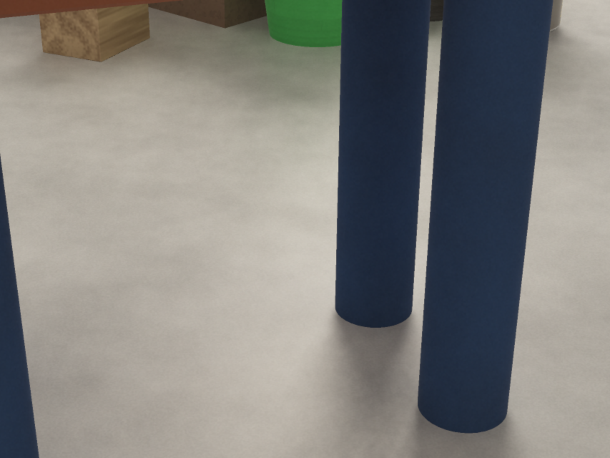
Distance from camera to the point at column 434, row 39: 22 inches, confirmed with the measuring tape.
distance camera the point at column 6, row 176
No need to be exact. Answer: approx. 16 inches
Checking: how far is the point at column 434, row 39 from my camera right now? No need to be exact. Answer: 22 inches
